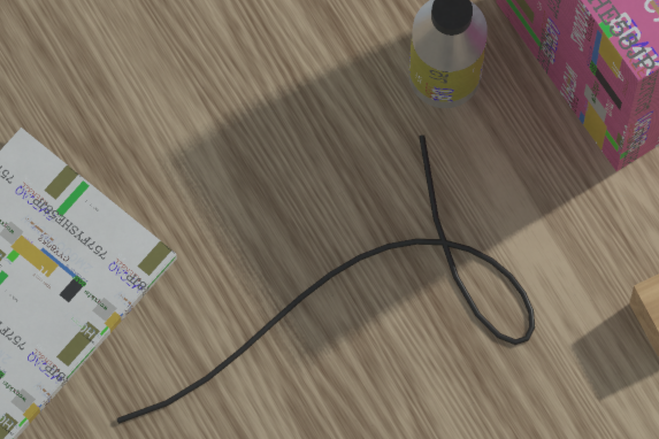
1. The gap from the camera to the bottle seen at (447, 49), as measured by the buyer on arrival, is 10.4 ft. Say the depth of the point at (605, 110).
10.5 ft
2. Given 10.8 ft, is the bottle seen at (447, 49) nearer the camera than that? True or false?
True
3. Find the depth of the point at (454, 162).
10.7 ft
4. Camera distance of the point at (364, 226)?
10.6 ft
